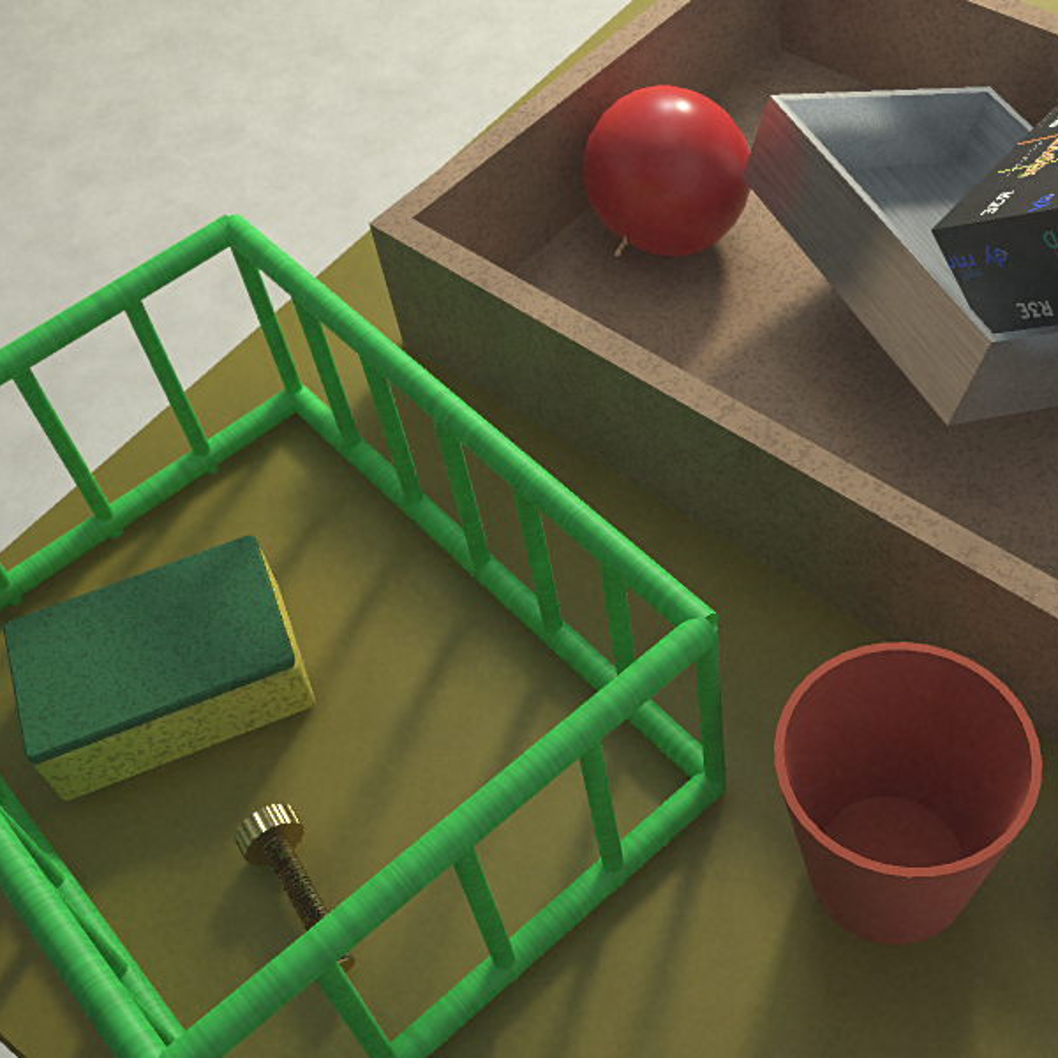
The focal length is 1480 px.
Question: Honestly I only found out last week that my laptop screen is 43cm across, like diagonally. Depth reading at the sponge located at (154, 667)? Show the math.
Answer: Real span ~ 7.5 cm
Opposite edges: (120, 583), (182, 755)
Apparent span = sqrt((182 - 120)**2 + (755 - 583)**2) = 183 px
Distance = focal length * real span / apparent span = 1480 * 7.5 / 183 = 60.7 cm
